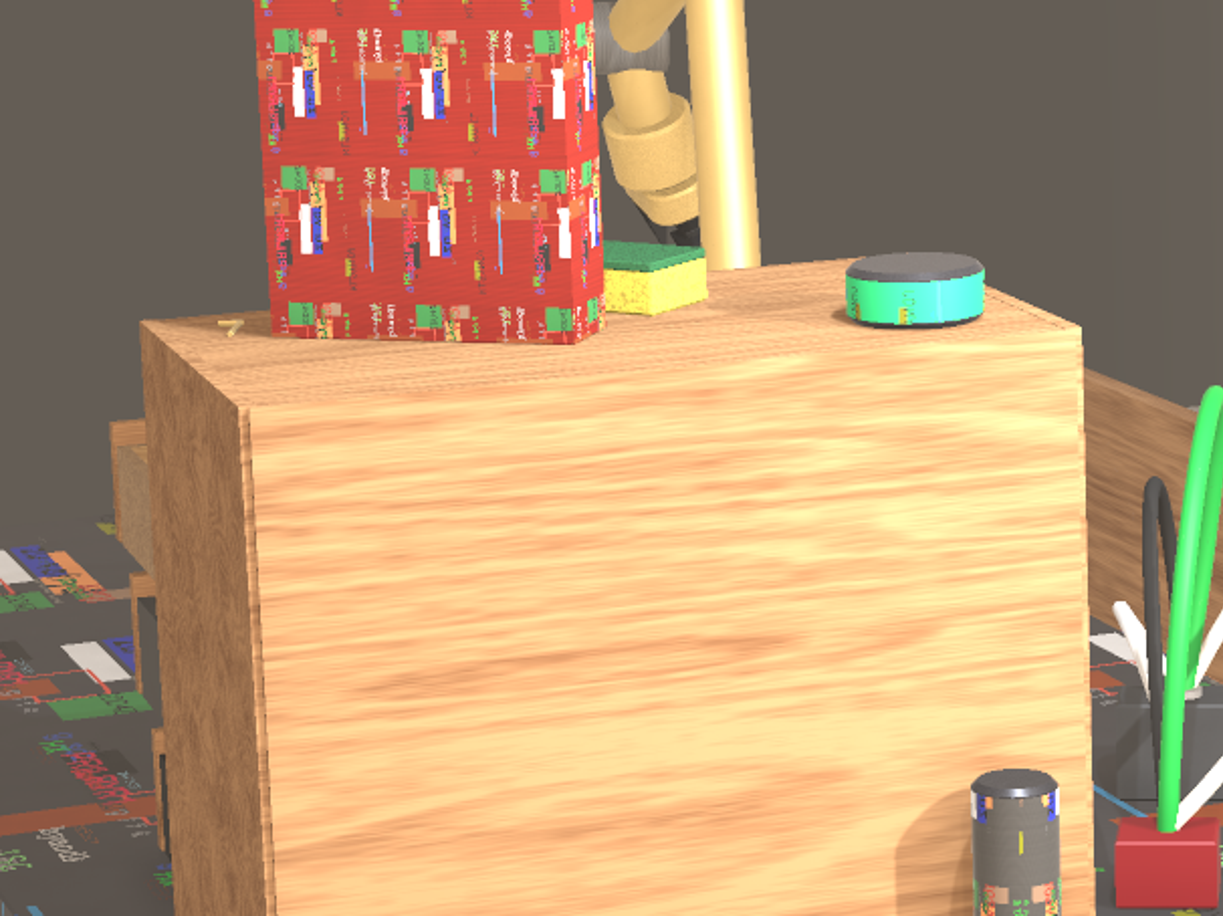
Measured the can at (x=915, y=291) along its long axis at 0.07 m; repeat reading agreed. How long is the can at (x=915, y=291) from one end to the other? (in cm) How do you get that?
True size ≈ 7.0 cm, as given
Answer: 7.0 cm
